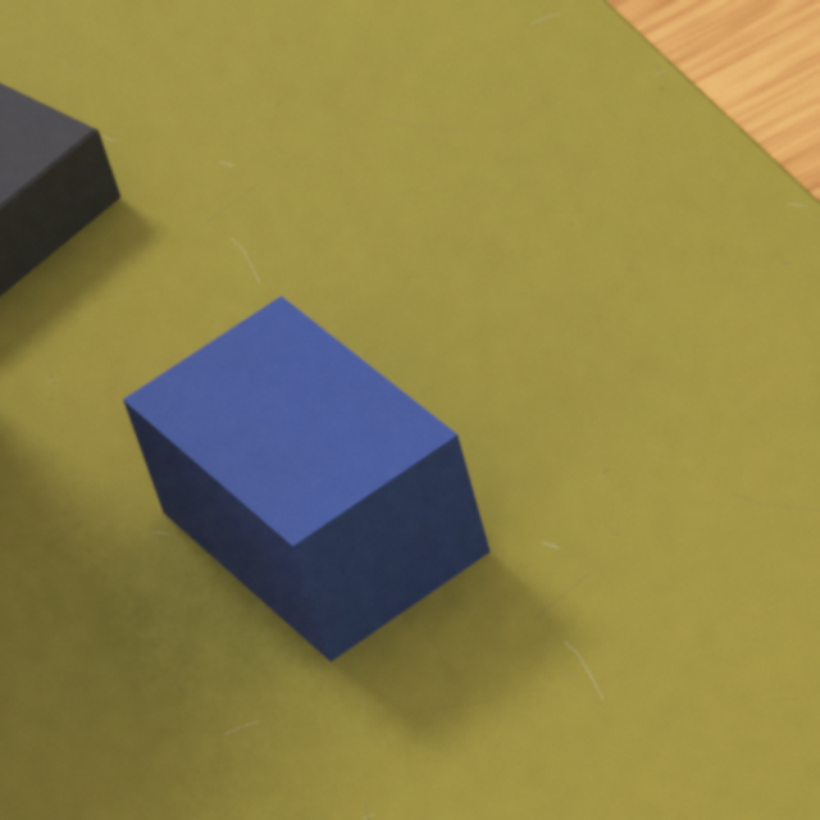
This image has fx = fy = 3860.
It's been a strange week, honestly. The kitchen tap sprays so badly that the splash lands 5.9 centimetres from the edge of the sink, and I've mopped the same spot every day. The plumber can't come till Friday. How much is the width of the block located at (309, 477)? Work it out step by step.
Depth: about 92.6 cm
Edge pixels: (183, 360), (438, 587)
Size in the image = sqrt((438 - 183)^2 + (587 - 360)^2) = 341 px
Actual size = depth * size in the image / focal length = 92.6 * 341 / 3860 = 8.2 cm
